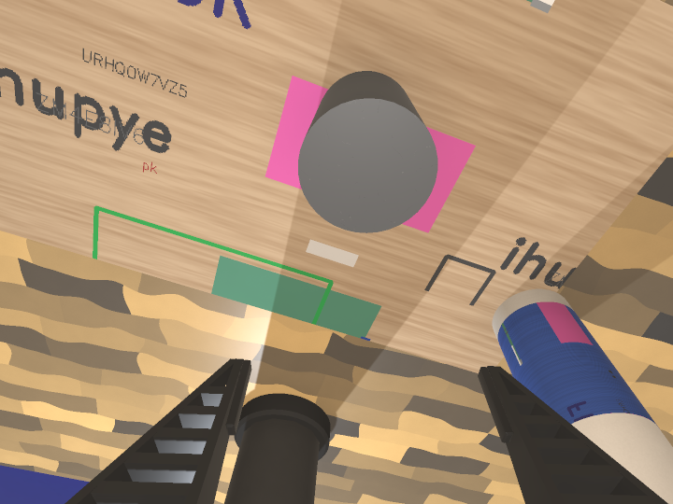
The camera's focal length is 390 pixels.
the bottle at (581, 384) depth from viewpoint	22 centimeters.
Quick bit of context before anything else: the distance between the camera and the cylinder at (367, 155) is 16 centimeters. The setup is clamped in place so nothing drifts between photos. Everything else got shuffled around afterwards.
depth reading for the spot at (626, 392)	22 centimeters.
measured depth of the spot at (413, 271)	29 centimeters.
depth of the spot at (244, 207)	27 centimeters.
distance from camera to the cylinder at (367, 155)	16 centimeters.
